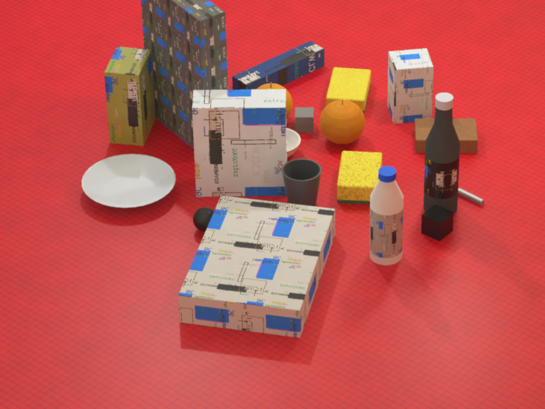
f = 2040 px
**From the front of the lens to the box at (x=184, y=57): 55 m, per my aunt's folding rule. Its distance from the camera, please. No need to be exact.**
55 m can't be right. It looks like about 3.7 m.

